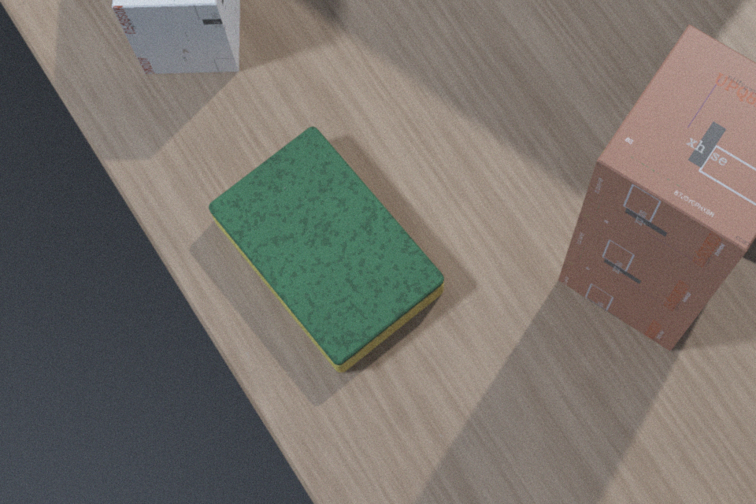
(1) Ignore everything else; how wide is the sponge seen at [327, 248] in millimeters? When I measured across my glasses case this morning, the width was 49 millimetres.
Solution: 75 millimetres
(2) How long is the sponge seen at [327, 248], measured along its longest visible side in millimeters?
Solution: 116 millimetres
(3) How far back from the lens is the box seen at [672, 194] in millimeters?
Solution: 569 millimetres
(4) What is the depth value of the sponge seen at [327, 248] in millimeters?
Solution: 740 millimetres
